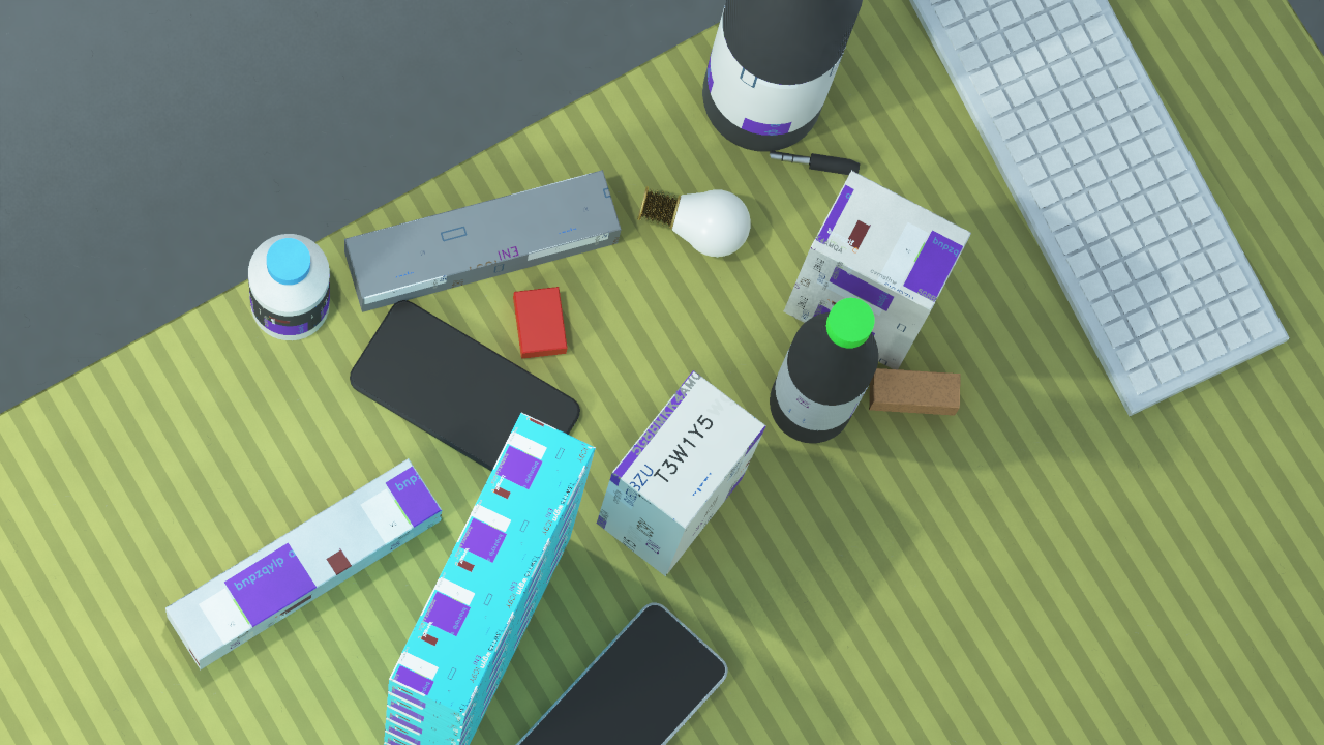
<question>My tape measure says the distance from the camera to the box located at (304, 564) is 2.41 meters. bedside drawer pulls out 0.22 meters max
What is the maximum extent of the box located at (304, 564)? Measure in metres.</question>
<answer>0.17 meters</answer>
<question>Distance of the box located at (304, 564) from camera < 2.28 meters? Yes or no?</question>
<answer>no</answer>
